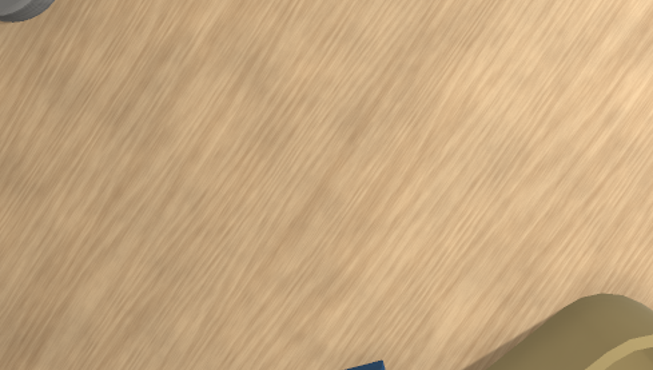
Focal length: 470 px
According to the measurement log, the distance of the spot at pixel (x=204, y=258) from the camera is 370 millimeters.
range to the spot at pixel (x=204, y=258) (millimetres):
370
